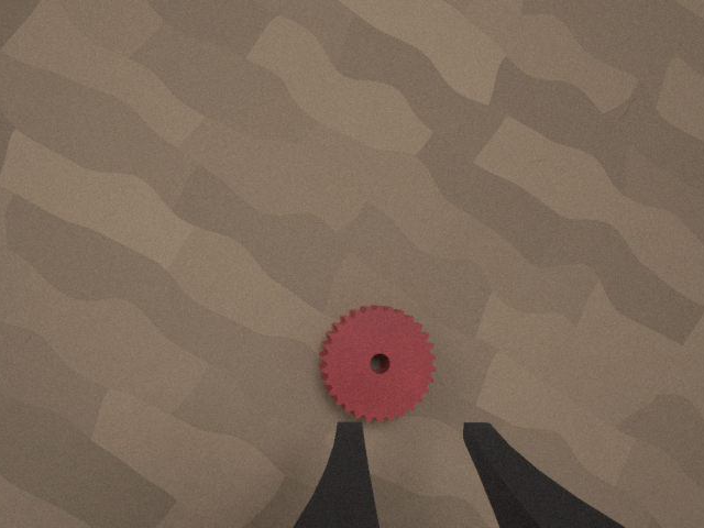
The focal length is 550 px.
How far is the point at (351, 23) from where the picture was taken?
roughly 21.2 centimeters
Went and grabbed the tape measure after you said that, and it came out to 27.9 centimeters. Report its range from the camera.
27.9 centimeters
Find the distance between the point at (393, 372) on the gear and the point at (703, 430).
roughly 17.5 centimeters
